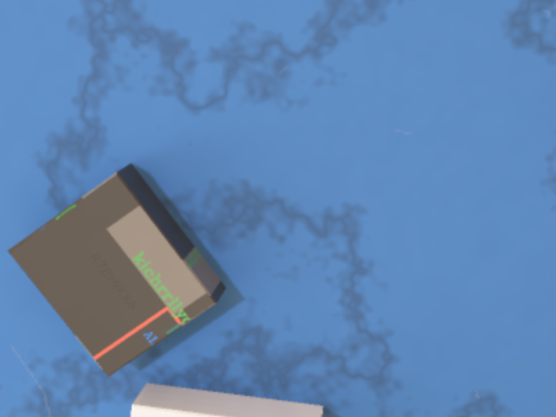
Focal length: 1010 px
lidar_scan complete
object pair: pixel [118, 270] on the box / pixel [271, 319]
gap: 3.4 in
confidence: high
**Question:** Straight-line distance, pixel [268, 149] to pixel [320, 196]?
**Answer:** 1.4 in.

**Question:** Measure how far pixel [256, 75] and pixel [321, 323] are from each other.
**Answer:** 5.4 in.

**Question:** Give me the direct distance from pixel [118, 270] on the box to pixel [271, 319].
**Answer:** 3.4 in.

